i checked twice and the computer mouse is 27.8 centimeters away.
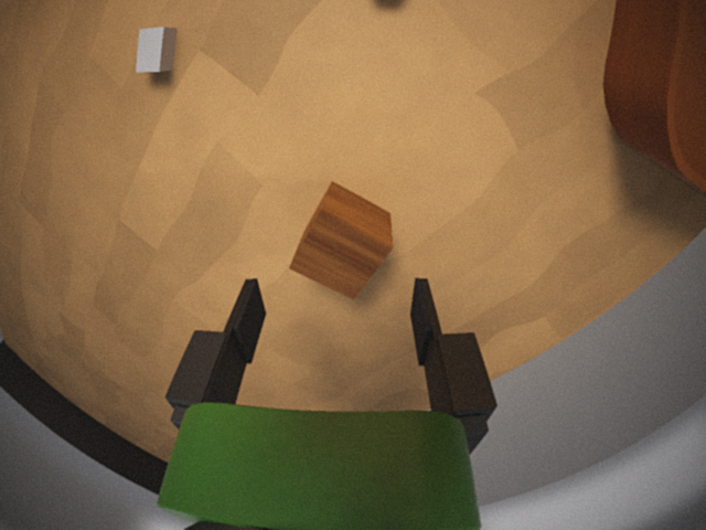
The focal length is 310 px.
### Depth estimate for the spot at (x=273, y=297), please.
Roughly 23.4 centimeters.

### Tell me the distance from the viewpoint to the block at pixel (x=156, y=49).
Roughly 12 centimeters.

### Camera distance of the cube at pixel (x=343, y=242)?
Roughly 15.5 centimeters.

